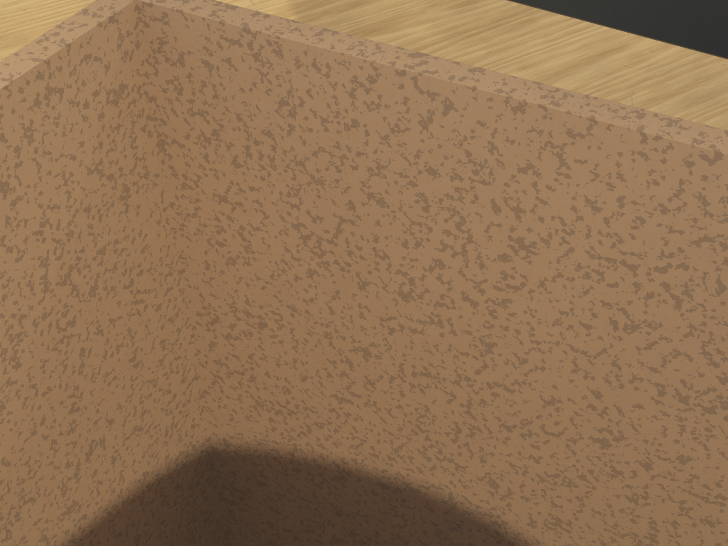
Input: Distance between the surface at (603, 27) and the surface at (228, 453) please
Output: Measured point to point, the surface at (603, 27) and the surface at (228, 453) are 44.8 cm apart.
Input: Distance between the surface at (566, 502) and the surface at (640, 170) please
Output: Taking depth into account, the surface at (566, 502) and the surface at (640, 170) are 8.8 cm apart.
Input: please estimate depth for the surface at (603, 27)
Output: Relative to the camera, the surface at (603, 27) sits at a depth of 64.7 cm.
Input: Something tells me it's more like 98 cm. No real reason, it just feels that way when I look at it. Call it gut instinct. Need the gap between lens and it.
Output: Along the camera's viewing axis, the surface at (603, 27) is 64.7 cm out.
